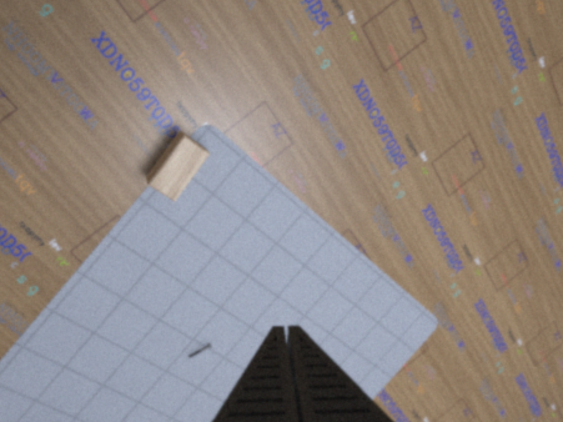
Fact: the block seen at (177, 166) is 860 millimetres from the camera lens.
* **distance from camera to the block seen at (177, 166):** 860 millimetres
